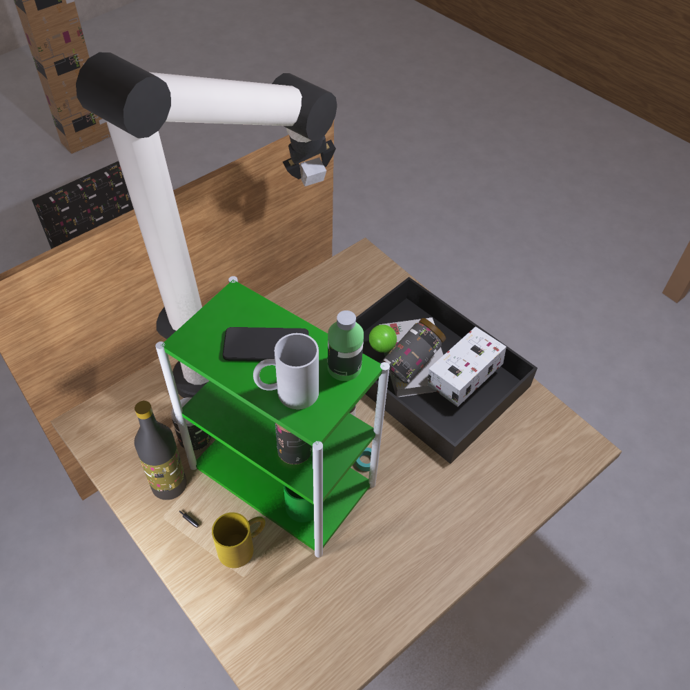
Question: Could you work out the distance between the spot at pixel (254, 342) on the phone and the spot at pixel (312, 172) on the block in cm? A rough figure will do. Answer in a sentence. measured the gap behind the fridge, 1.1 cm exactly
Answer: It comes to 56 cm.

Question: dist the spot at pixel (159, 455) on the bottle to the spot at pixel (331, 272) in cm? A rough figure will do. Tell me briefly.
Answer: Somewhere around 77 cm.

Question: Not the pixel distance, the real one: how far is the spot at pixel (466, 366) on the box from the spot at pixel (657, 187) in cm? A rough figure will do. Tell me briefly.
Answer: Looks like 200 cm.

